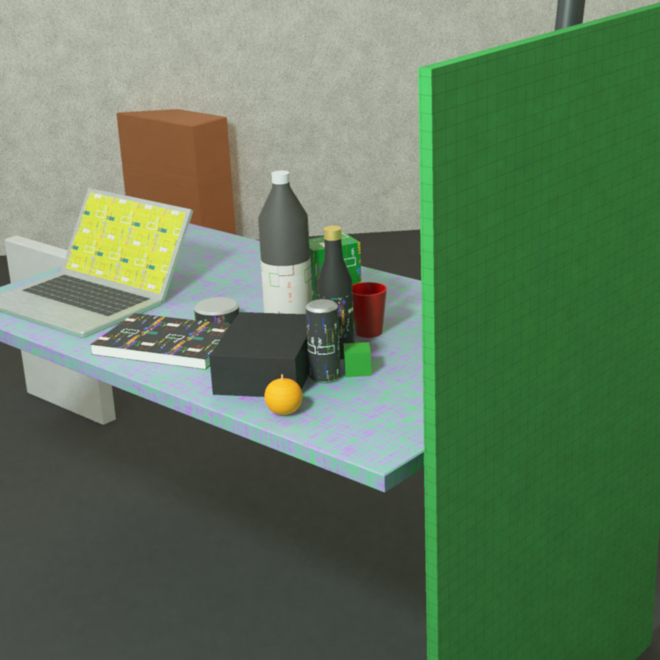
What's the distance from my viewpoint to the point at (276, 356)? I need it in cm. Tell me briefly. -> I'd say 199 cm.
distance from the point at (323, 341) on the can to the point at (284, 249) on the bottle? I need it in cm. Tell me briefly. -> About 20 cm apart.
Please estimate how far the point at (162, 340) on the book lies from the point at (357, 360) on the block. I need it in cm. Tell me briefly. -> I'd say 38 cm.
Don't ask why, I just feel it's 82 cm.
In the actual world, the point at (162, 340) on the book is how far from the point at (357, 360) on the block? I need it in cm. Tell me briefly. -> My estimate is 38 cm.
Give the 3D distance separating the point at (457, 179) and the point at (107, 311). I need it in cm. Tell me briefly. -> 103 cm
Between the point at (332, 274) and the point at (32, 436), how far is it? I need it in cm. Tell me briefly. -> They're about 156 cm apart.
